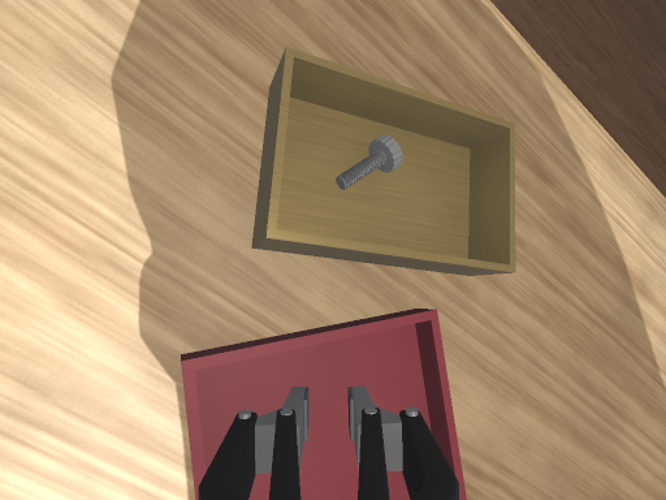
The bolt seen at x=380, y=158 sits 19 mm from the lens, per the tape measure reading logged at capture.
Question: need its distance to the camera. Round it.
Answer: 19 mm can't be right. It looks like about 19 centimetres.

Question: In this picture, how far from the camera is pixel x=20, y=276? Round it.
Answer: 14 centimetres

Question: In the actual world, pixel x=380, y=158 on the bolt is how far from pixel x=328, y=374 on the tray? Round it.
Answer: 11 centimetres

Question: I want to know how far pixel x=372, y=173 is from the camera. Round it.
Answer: 20 centimetres

